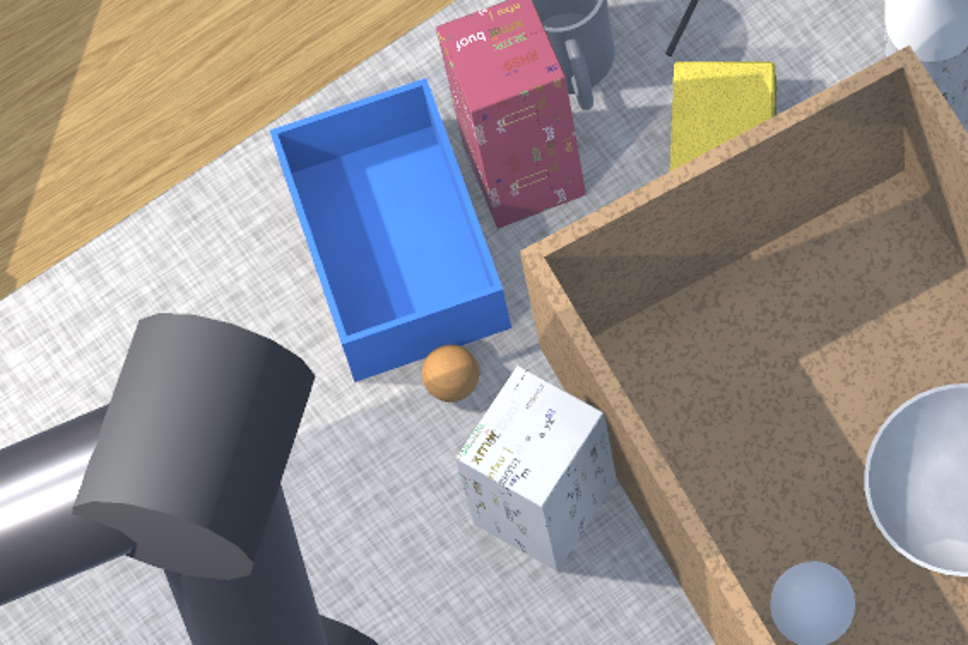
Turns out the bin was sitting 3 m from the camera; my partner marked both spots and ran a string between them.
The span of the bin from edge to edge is 0.12 m.
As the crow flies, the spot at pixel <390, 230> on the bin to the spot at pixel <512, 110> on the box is 0.2 m.
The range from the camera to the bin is 3 m.
